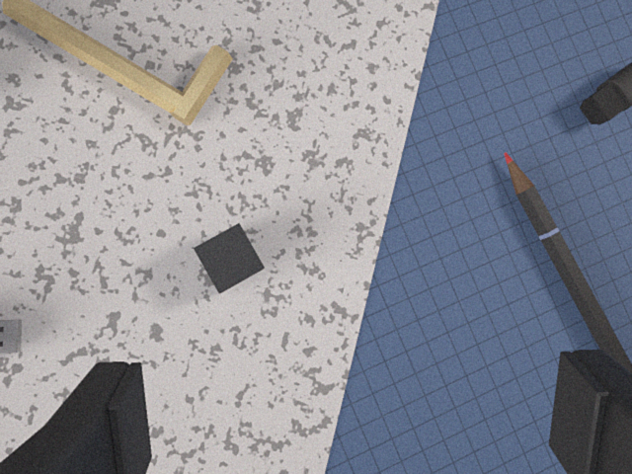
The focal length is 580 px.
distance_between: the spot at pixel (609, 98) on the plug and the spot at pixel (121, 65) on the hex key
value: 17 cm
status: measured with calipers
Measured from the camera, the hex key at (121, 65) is 18.9 cm away.
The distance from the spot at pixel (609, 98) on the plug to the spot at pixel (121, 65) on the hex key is 17 cm.
